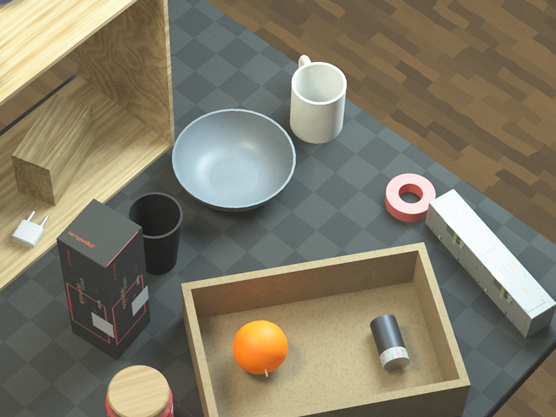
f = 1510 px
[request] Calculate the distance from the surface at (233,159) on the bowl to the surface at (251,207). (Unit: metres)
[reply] 0.11 m
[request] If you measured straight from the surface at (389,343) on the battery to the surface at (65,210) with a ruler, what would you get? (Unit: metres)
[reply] 0.46 m
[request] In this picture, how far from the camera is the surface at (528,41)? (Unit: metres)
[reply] 3.05 m
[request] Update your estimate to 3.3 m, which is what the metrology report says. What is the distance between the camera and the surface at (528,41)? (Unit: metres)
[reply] 3.3 m
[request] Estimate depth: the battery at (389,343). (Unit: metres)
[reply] 1.95 m
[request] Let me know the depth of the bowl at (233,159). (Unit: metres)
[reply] 2.16 m
